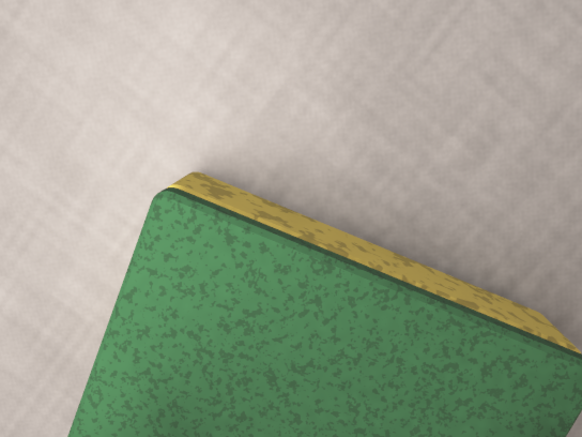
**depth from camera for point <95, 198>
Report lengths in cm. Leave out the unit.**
12.8

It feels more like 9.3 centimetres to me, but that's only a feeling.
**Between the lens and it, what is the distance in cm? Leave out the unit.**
12.8

